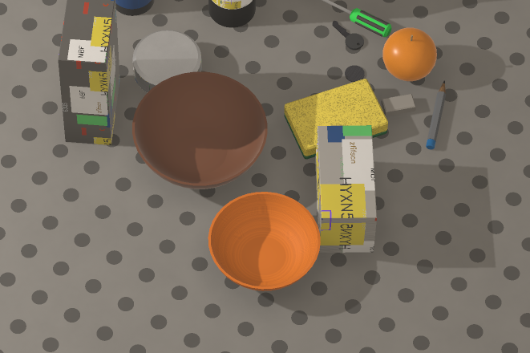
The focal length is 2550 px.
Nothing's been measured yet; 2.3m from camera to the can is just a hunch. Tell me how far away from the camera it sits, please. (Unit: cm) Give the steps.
True size ≈ 8.5 cm
Edges: (133, 68), (196, 44)
Apparent size = √((196 - 133)² + (68 - 44)²) = 67 px
Depth = focal length × true size / apparent size = 2550 × 8.5 / 67 = 323.5 cm
